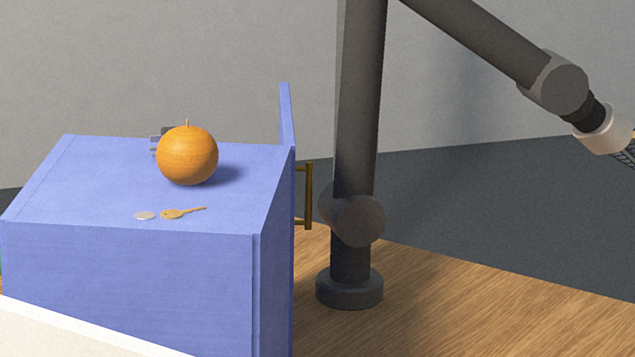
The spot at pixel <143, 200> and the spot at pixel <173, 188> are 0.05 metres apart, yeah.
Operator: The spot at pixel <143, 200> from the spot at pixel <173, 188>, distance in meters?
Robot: 0.05 metres
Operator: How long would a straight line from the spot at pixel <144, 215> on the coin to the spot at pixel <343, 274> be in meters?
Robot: Approx. 0.59 metres
